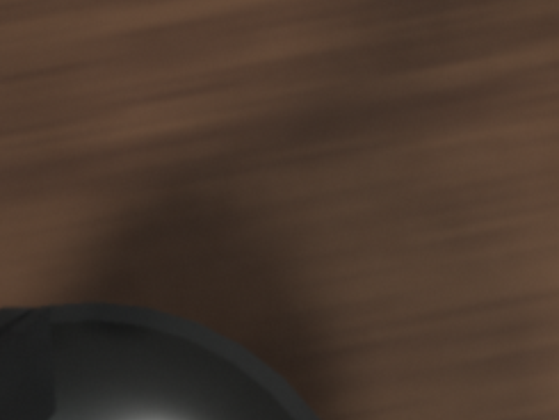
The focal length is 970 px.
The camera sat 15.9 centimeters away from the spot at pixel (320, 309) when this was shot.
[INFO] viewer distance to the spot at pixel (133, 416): 15.4 centimeters
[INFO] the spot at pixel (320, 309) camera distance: 15.9 centimeters
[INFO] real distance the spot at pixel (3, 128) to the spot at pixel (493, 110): 8.5 centimeters
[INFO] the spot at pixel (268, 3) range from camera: 17.3 centimeters
